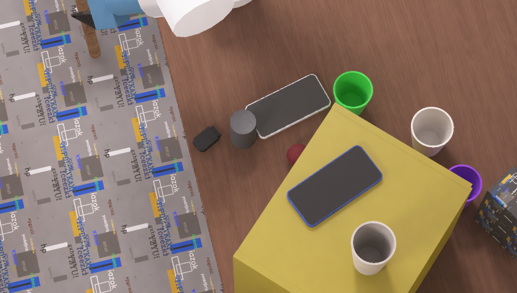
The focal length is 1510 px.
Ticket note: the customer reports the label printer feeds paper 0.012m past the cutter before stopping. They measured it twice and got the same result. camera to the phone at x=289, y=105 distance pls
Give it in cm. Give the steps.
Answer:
Physical span ≈ 6.8 cm
Endpoints: (279, 89), (296, 123)
Apparent span = sqrt((296 - 279)^2 + (123 - 89)^2) = 38 px
Depth = focal length * physical span / apparent span = 1510 * 6.8 / 38 = 270.2 cm
